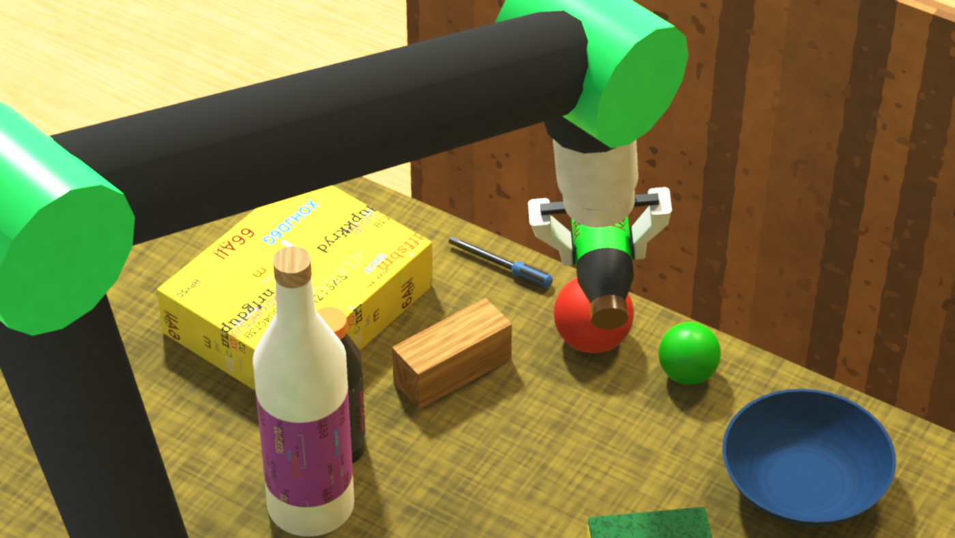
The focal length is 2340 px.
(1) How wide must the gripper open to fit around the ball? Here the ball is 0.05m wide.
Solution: 0.05m.
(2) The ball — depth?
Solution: Around 1.88m.
